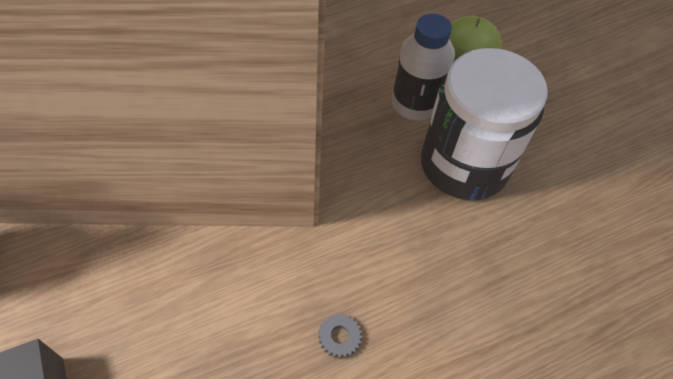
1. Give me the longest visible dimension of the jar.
About 131mm, I think.
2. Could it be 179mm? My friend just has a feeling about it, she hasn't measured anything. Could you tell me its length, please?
It comes to about 131mm.
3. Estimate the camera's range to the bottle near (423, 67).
Roughly 522mm from the viewpoint.
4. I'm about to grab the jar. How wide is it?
Probably around 78mm.
